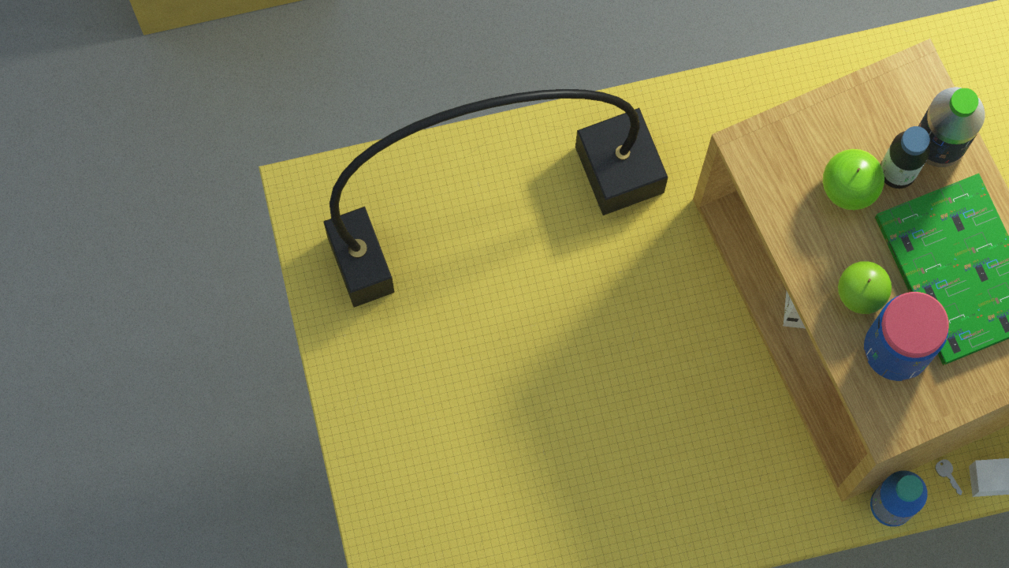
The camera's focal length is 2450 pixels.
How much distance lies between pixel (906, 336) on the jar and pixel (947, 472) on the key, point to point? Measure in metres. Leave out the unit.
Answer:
0.43
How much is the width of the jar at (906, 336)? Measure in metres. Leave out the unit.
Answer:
0.08
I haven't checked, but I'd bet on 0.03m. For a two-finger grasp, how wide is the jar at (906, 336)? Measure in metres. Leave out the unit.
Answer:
0.08
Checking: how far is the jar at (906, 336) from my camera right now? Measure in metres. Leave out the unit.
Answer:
2.66
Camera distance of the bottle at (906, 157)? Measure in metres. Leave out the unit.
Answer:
2.74
